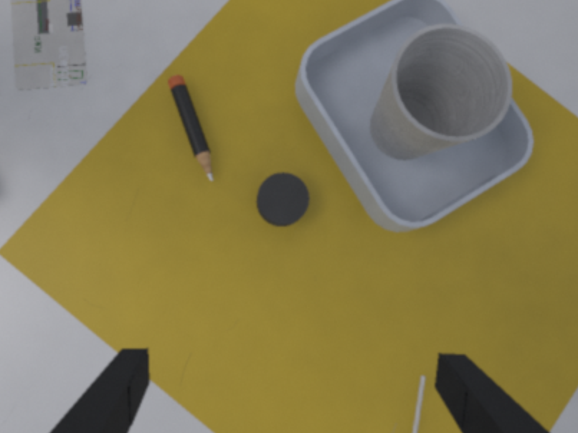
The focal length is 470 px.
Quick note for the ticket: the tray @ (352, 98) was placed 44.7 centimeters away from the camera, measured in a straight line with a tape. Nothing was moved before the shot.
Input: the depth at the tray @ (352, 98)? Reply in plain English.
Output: That's 44.7 centimeters.
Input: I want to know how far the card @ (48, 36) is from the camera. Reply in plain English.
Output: It's 42.6 centimeters away.
